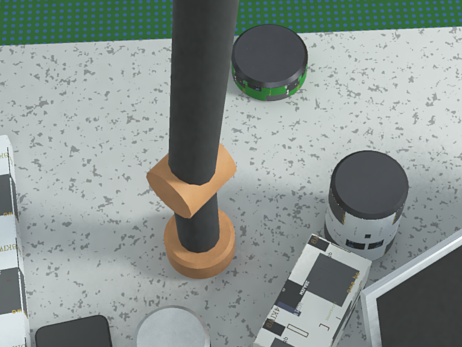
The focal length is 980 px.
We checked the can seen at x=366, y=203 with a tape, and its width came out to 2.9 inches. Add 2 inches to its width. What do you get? 4.9 inches
